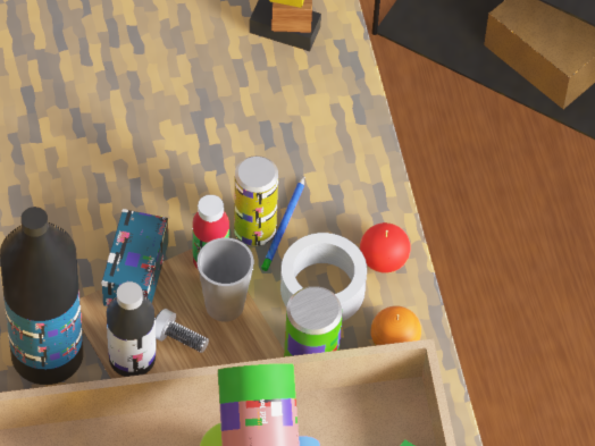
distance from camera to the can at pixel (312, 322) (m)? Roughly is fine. 3.2 metres
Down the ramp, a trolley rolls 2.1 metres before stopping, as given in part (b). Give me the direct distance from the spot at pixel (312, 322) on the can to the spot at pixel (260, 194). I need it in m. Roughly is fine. 0.2 metres
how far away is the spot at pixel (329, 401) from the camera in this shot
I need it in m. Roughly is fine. 3.3 metres
